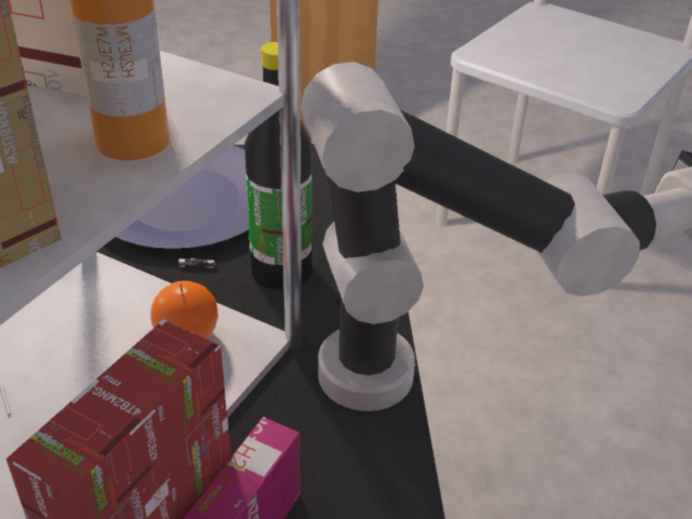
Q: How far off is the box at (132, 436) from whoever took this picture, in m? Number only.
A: 0.619
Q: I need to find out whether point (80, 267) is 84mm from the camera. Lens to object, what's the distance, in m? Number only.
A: 1.079
